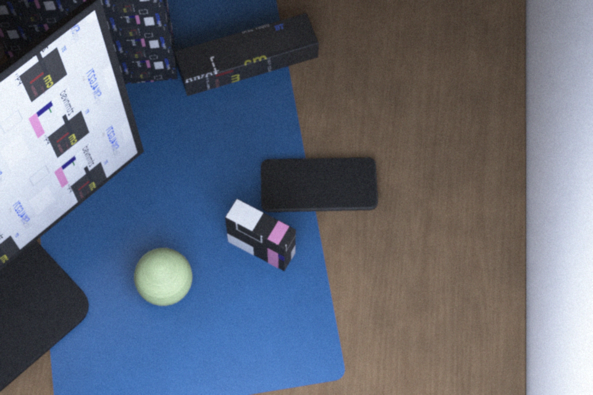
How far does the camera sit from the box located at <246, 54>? 137cm
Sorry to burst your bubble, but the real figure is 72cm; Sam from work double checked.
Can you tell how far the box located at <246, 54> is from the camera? 72cm
